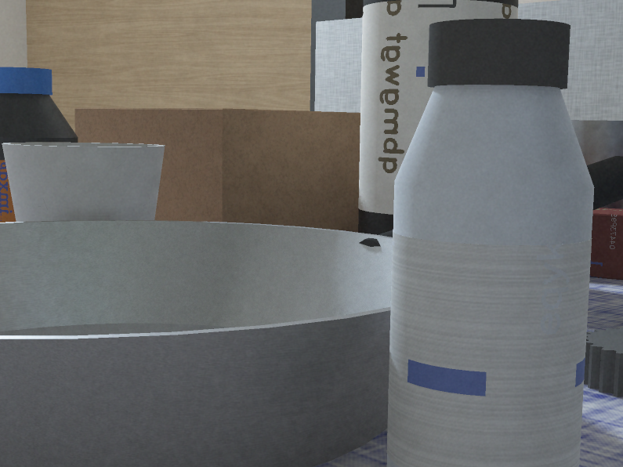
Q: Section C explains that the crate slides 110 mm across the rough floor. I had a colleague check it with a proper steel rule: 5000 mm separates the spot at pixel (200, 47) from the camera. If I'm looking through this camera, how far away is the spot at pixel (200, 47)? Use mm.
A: 5000 mm.
